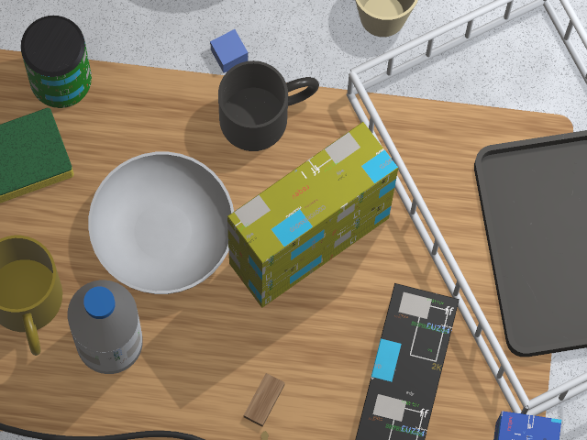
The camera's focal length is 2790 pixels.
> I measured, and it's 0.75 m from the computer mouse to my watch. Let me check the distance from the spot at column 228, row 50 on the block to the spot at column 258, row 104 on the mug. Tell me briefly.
approx 0.07 m
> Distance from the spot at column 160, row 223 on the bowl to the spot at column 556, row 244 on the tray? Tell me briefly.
Looks like 0.42 m.
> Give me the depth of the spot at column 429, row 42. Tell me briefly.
Depth: 2.93 m.
